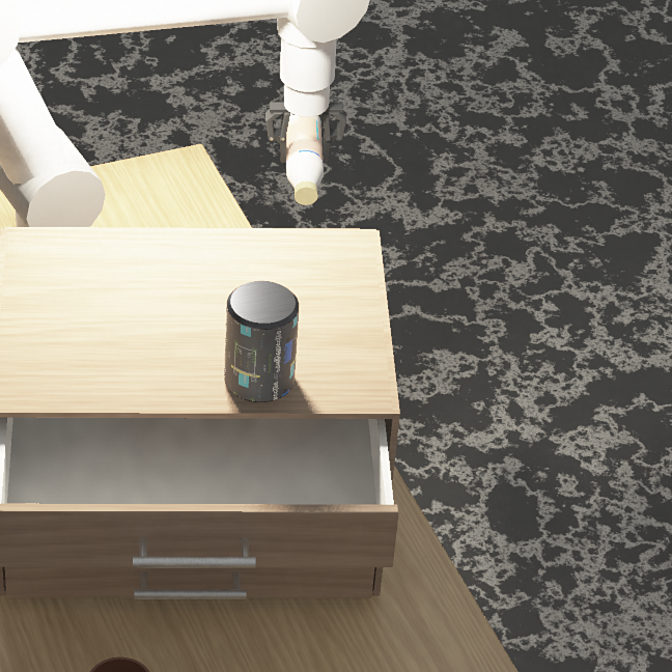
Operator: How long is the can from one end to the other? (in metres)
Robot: 0.13 metres.
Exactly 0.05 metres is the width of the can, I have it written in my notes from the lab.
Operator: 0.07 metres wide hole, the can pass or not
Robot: Yes.
